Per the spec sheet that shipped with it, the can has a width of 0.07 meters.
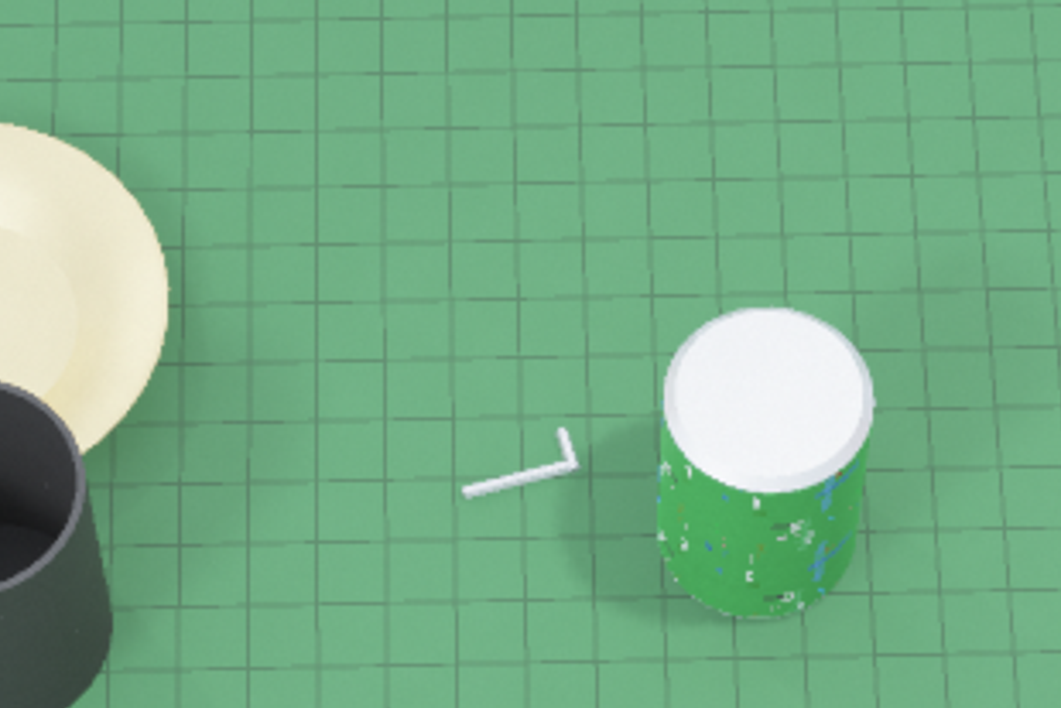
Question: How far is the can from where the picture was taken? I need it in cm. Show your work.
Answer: Real span = 7.0 cm (as stated)
Opposite edges: (663, 458), (865, 468)
Span in pixels = √((865 - 663)² + (468 - 458)²) = 202 px
Focal length ≈ 4630 px
Depth = focal length · real span / span in pixels = 4630 · 7.0 / 202 = 160.4 cm
